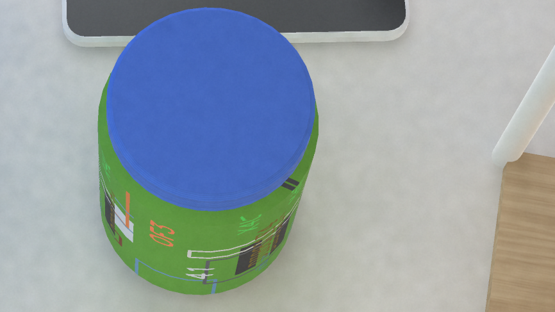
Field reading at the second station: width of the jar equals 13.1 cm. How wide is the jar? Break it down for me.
Real span: about 13.1 cm (as stated)
There's nothing to calculate: the width is 13.1 cm.
